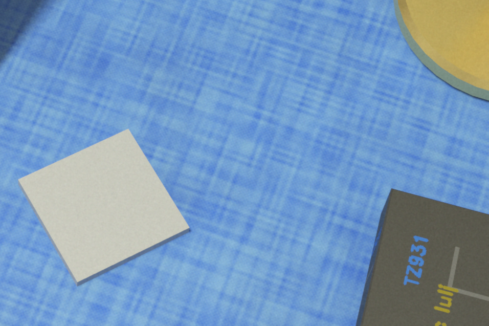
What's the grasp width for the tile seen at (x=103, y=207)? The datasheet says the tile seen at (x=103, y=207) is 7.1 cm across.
7.1 cm
